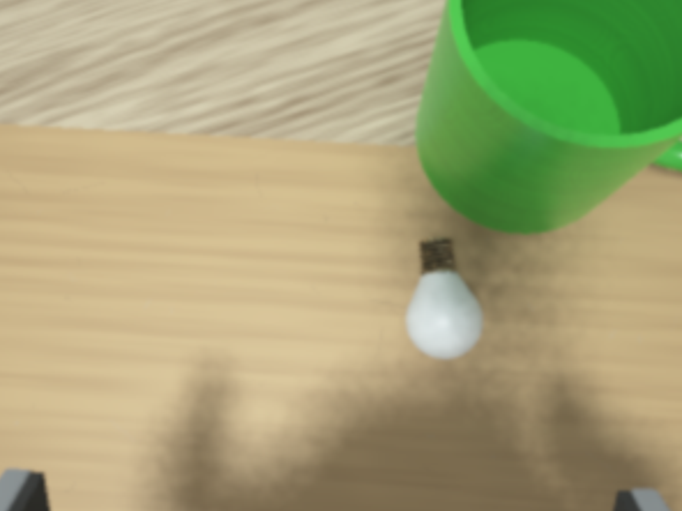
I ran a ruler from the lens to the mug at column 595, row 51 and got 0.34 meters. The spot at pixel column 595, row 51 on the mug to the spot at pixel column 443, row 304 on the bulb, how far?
About 0.141 meters
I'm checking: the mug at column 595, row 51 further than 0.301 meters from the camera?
Yes
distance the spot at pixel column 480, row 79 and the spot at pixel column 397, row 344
About 0.137 meters
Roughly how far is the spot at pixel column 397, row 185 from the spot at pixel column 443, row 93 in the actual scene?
About 0.081 meters
